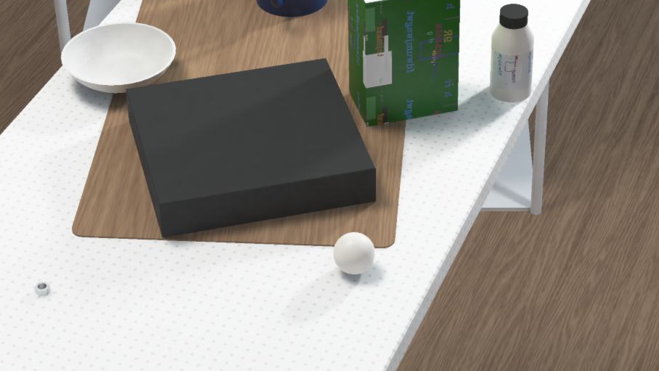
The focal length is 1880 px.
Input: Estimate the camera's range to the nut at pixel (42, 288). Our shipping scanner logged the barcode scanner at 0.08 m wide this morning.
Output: The camera is 1.78 m from the nut at pixel (42, 288).
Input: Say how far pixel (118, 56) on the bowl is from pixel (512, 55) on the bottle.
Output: Somewhere around 0.44 m.
